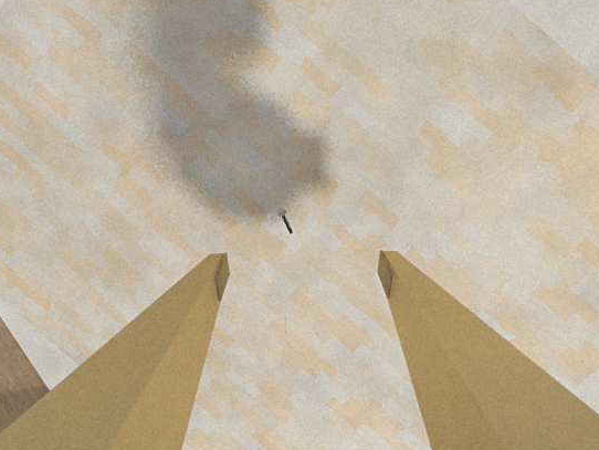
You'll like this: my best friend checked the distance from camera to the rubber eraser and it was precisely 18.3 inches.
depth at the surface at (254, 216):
9.7 inches
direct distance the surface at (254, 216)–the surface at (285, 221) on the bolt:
1 inch
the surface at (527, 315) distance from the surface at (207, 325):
9.5 inches
